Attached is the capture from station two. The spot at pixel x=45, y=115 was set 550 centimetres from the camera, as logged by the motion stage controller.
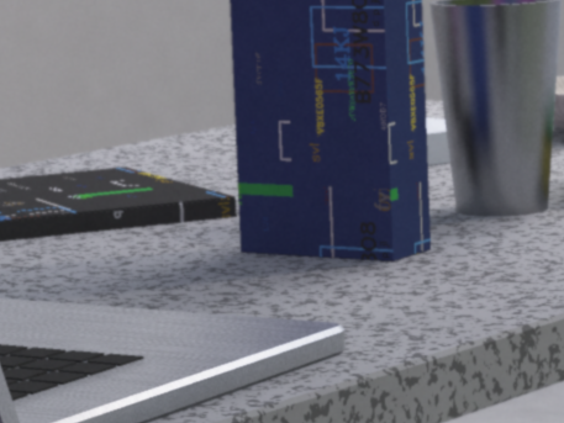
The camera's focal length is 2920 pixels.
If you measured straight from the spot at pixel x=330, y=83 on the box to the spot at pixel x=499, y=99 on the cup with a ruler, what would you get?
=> Approx. 14.9 centimetres.
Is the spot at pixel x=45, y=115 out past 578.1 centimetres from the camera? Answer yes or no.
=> No.
